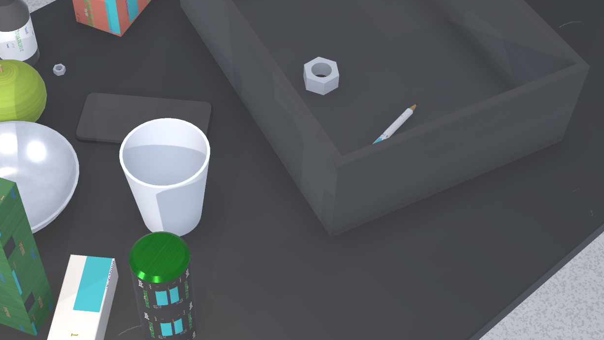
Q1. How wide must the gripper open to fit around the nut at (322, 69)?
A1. roughly 4.1 cm

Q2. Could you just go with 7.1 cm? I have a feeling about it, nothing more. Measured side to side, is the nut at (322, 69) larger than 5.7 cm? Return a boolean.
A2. false

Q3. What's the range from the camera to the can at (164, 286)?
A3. About 81 cm from the camera.

